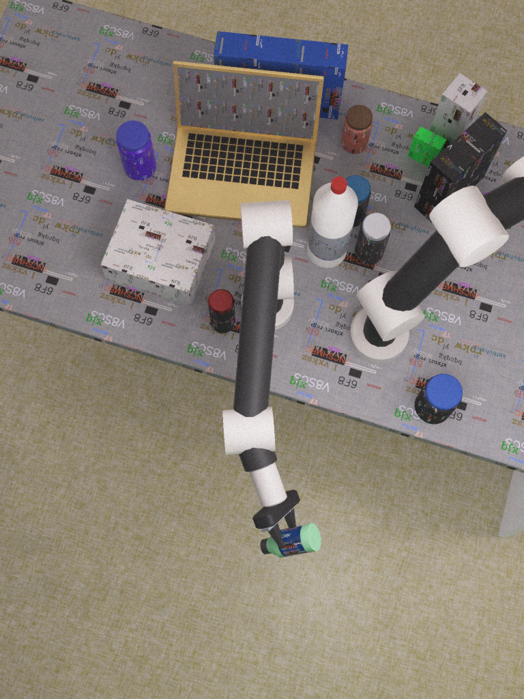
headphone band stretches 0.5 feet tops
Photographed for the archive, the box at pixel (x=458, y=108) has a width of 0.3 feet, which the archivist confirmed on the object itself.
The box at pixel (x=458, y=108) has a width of 0.3 feet.
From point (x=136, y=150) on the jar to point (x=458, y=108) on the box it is 2.5 feet.
